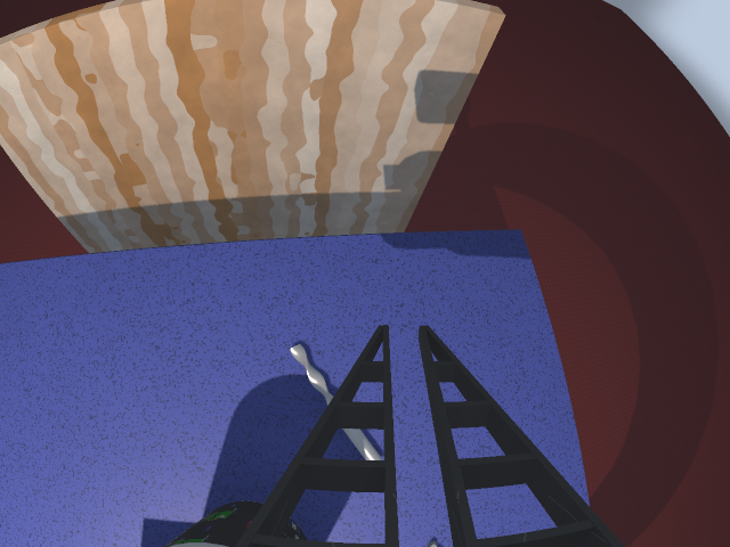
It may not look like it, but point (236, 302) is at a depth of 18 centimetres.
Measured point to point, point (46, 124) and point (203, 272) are 23.8 centimetres apart.
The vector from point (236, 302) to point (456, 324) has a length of 11.4 centimetres.
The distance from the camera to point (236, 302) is 18 centimetres.
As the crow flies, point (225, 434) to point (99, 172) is 30.2 centimetres.
